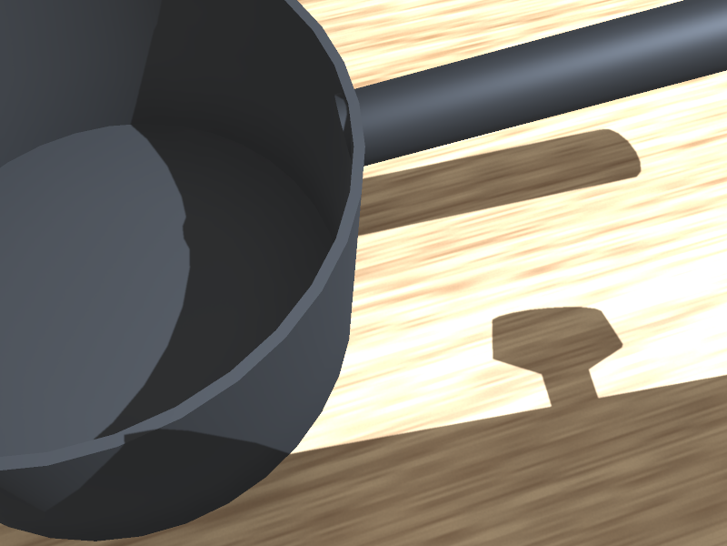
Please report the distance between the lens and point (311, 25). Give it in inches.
9.4 in.

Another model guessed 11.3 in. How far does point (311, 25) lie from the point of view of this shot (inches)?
9.4 in.

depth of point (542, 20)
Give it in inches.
14.6 in.

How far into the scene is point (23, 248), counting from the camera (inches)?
12 in.

